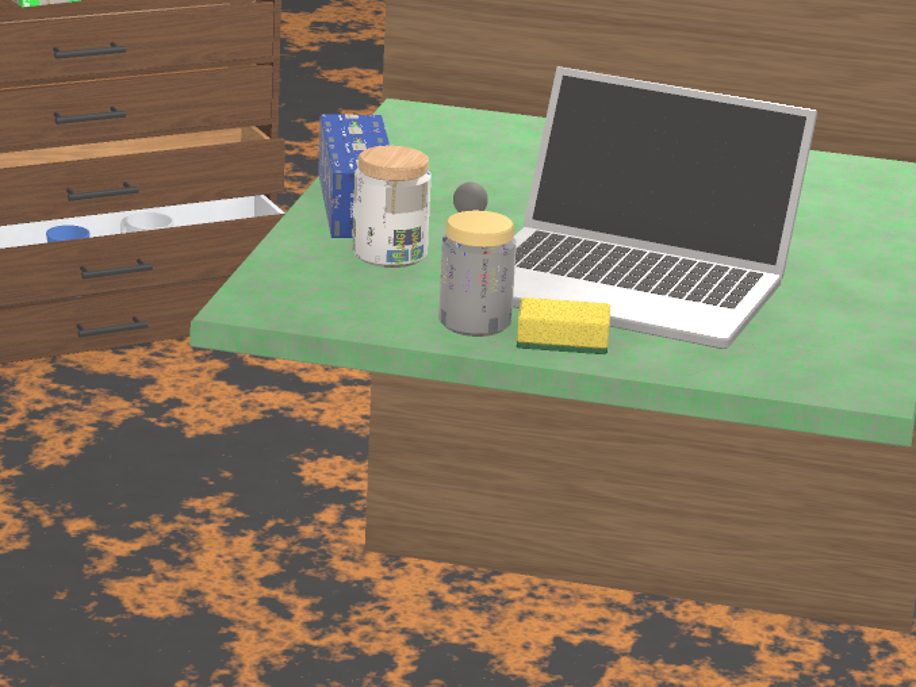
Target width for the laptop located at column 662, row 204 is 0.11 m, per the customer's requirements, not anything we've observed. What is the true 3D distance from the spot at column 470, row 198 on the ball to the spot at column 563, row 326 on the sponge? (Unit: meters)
About 0.37 m.
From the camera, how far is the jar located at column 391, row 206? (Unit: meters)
About 2.82 m.
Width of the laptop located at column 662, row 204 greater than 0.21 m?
Yep.
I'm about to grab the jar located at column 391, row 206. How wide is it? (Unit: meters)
About 0.08 m.
